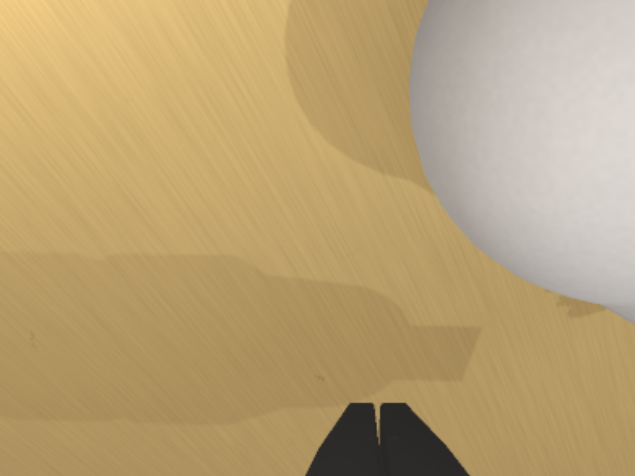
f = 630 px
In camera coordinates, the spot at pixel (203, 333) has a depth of 120 millimetres.
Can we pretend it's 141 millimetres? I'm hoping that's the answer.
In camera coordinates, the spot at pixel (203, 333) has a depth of 120 millimetres.
